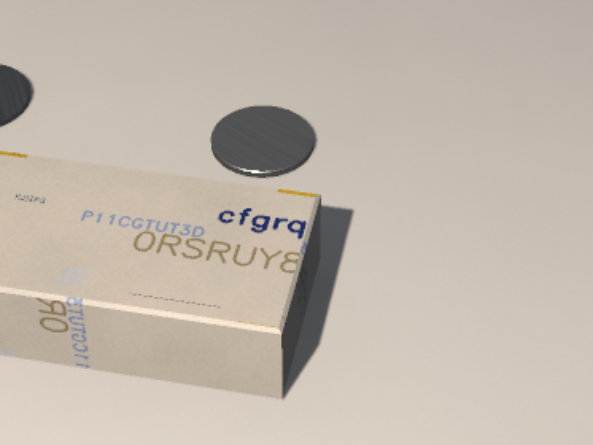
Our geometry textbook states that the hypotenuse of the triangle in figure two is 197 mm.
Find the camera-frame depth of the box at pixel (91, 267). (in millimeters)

Around 318 mm

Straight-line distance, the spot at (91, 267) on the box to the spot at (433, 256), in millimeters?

Around 79 mm

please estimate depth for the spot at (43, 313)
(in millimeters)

Around 316 mm

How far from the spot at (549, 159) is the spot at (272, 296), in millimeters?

Around 95 mm

